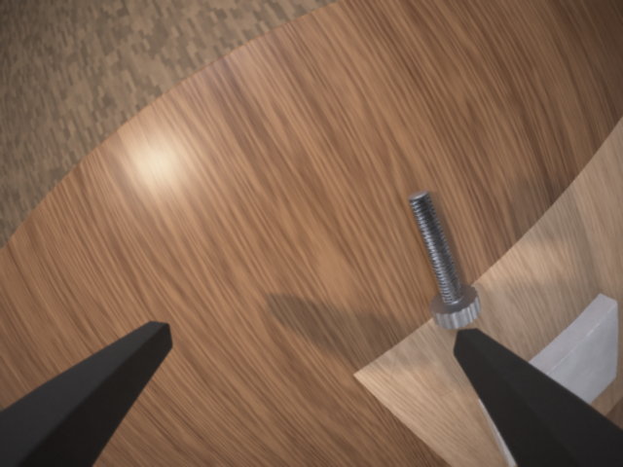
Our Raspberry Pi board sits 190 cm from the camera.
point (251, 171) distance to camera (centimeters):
15.5
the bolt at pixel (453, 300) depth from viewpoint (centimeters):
15.1
